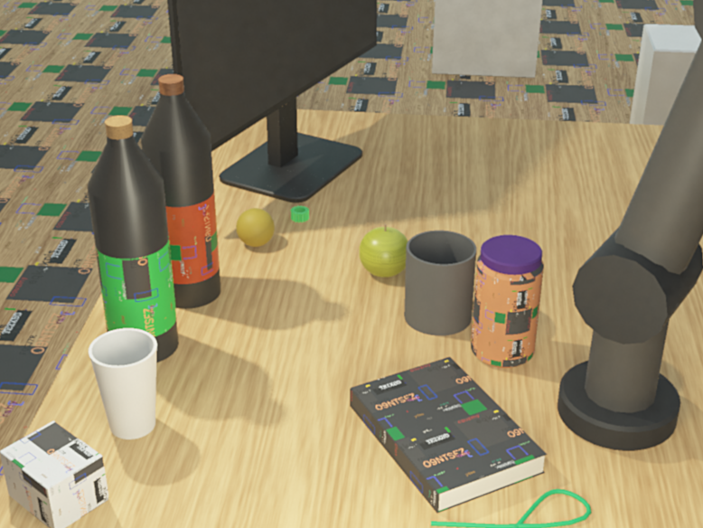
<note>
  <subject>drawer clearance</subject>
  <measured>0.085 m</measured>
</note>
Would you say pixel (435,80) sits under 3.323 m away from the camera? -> No.
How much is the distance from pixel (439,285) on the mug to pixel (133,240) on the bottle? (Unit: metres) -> 0.385 m.
